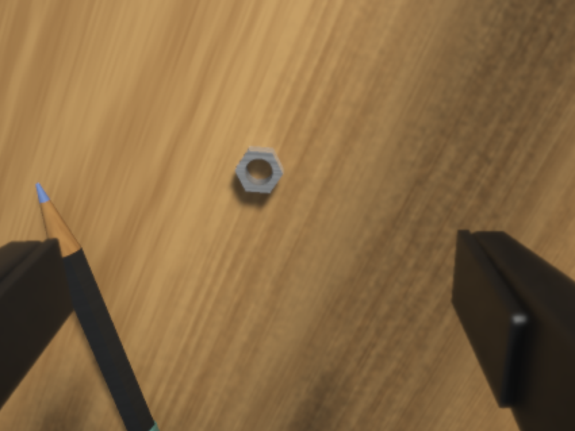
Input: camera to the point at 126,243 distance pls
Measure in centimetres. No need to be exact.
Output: 18 cm, roughly.
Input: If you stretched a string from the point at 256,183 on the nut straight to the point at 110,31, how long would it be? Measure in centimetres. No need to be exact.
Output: Just about 6 cm.
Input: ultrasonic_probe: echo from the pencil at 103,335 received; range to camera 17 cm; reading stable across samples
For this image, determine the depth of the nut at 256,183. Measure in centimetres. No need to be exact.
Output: That's 16 cm.
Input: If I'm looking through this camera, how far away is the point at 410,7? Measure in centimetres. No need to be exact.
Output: 14 cm from the camera.
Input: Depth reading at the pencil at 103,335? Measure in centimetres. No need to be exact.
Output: The camera is 17 cm from the pencil at 103,335.
